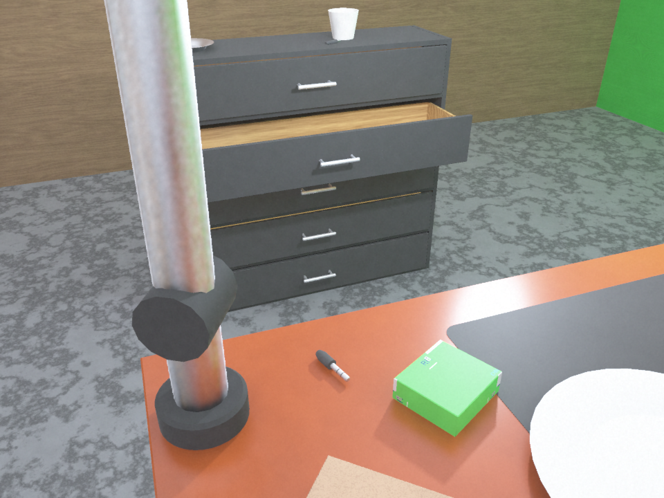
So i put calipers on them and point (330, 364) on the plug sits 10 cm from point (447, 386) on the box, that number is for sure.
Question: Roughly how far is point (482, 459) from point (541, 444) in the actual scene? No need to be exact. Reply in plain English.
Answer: It comes to 4 cm.

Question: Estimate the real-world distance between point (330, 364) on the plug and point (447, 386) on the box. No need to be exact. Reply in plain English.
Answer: 10 cm, going by the figure you gave.

